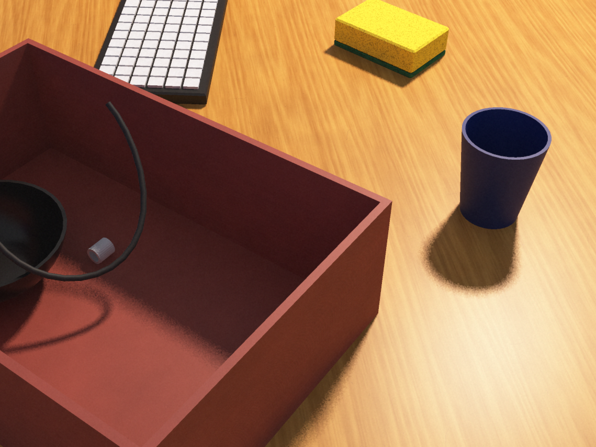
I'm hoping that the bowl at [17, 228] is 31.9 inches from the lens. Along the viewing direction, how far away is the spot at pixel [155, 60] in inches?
It's 36.4 inches away.

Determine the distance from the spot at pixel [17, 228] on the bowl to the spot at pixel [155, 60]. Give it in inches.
That's roughly 11.3 inches.

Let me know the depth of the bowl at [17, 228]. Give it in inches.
About 28.4 inches.

